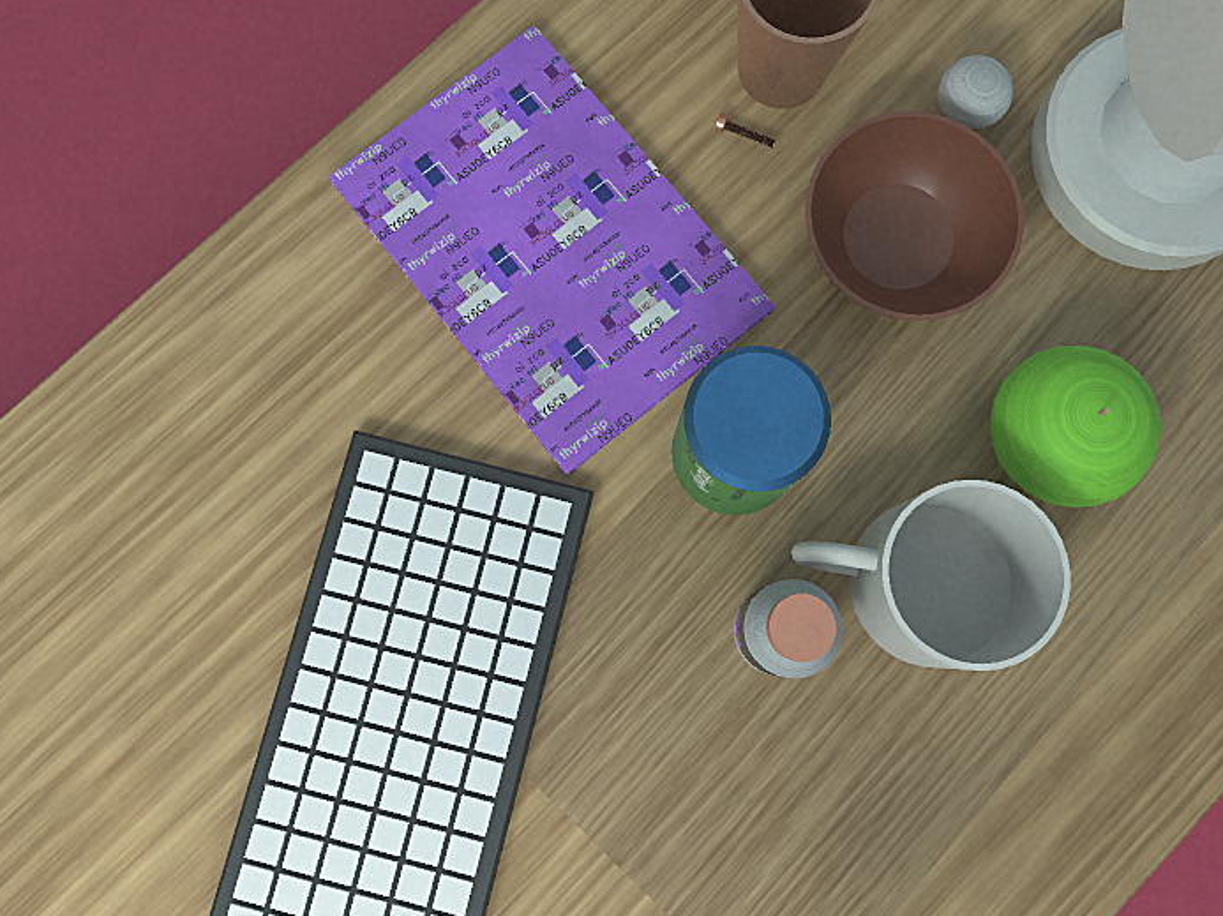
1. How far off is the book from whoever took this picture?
About 29.2 inches
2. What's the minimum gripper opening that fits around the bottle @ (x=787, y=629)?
About 1.7 inches
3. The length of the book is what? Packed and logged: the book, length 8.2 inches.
8.2 inches
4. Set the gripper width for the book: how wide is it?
About 5.6 inches
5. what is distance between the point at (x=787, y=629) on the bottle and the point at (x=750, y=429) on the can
About 3.6 inches
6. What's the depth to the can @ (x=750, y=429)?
About 23.8 inches
